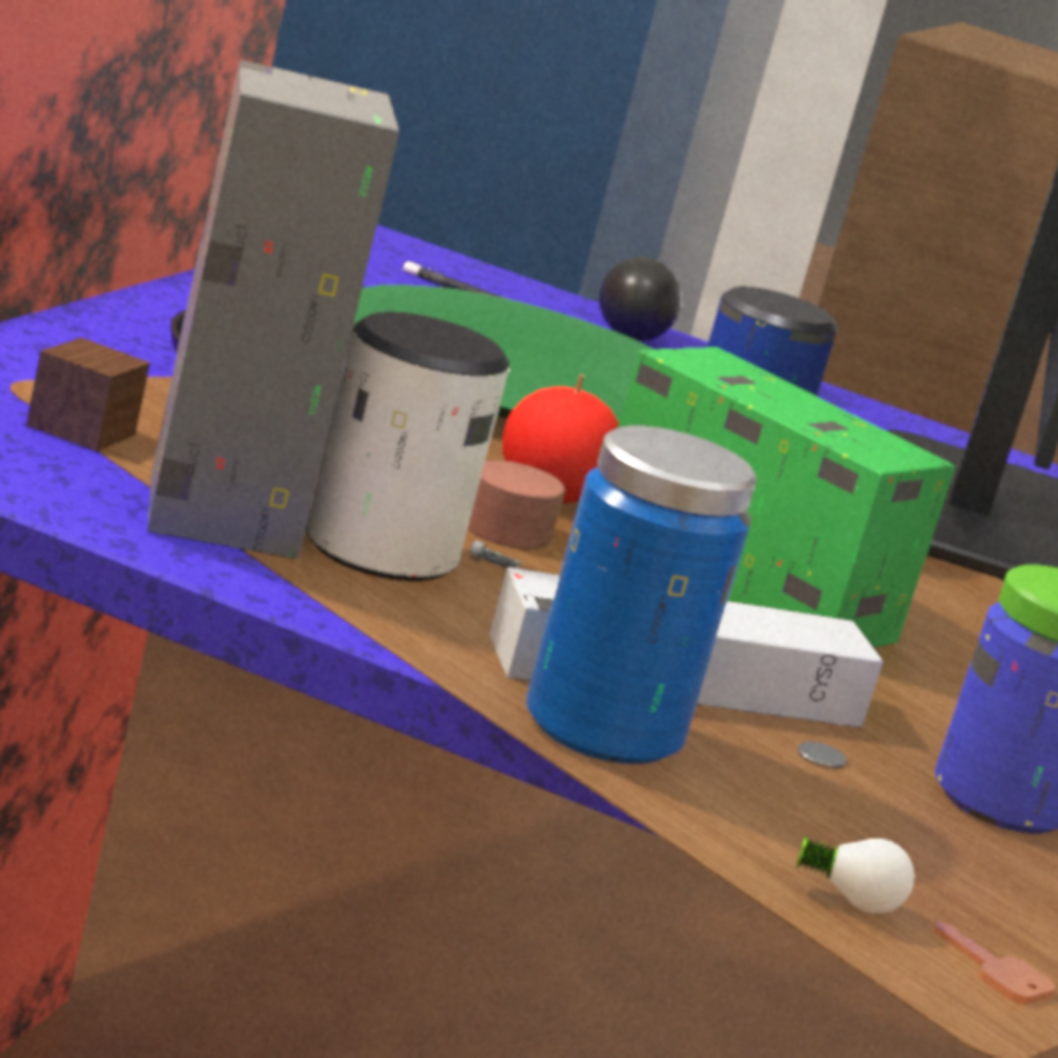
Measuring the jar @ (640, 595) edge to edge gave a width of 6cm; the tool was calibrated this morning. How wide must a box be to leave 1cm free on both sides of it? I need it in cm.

8cm

